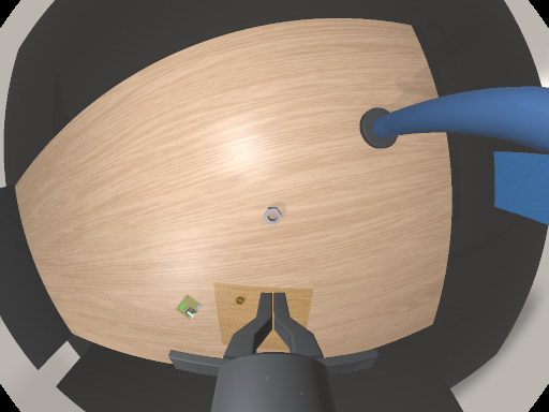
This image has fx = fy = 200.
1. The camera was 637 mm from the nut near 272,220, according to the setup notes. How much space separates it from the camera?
637 mm
